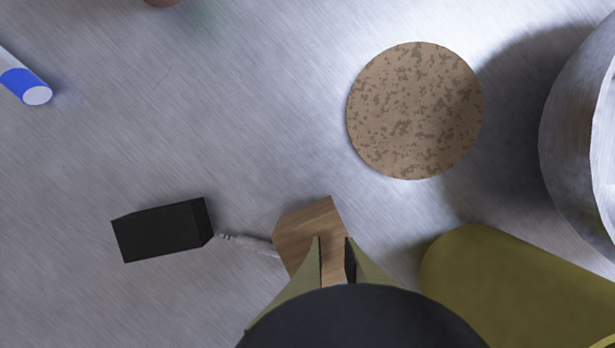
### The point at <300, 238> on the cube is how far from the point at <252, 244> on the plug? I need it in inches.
2

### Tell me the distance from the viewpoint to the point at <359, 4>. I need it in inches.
6.6

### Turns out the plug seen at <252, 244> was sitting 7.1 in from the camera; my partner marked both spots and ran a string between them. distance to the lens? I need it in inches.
7.1

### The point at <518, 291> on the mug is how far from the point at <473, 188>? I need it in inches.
3.2

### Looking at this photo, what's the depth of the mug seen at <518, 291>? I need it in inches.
4.6

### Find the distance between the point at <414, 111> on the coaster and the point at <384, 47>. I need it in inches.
1.9

